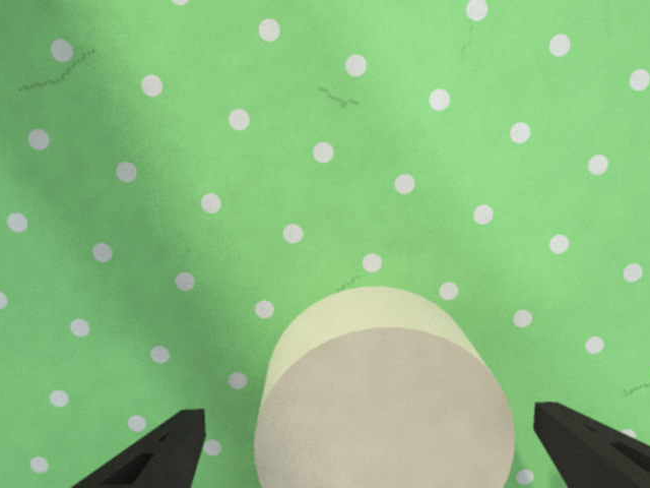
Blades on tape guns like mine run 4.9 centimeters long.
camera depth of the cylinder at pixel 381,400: 9.4 centimeters
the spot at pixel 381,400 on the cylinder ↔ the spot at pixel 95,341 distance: 6.7 centimeters
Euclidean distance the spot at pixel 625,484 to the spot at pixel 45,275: 11.4 centimeters
